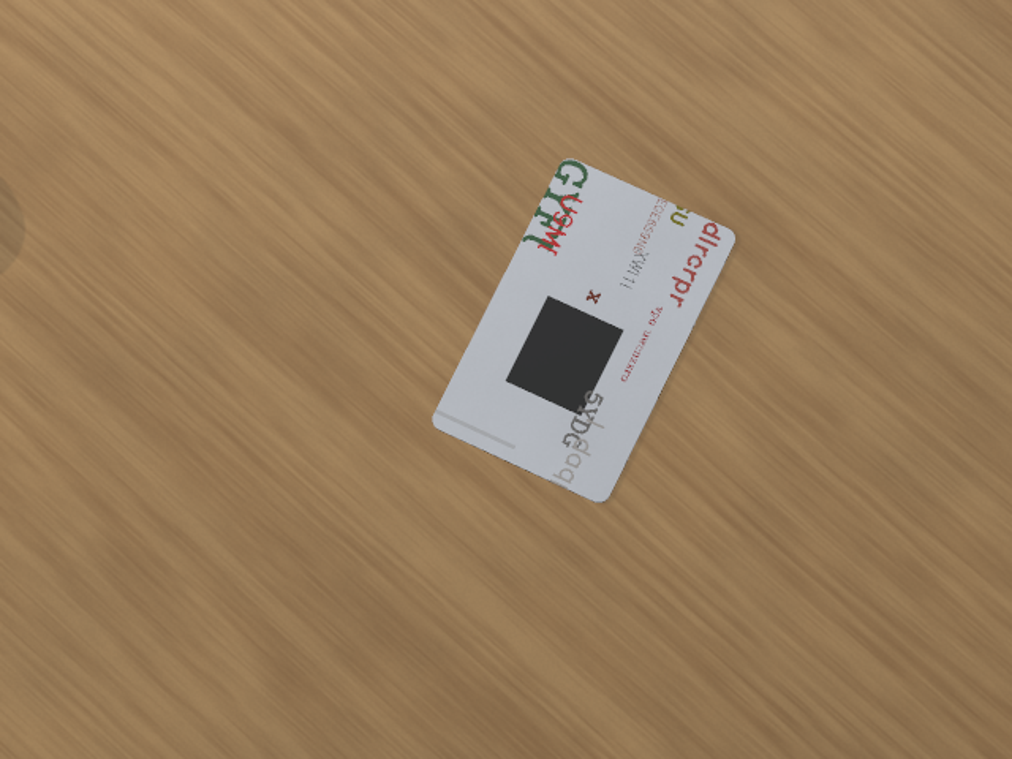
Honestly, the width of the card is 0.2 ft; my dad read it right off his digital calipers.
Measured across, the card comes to 0.2 ft.
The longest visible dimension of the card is 0.3 ft.
